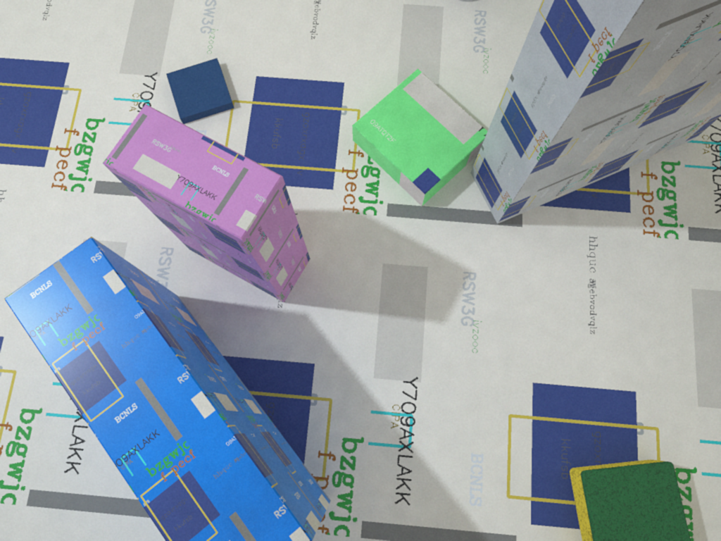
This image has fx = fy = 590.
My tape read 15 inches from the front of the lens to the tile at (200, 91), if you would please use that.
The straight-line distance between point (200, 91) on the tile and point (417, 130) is 5.6 inches.
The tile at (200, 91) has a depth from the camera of 15 inches.
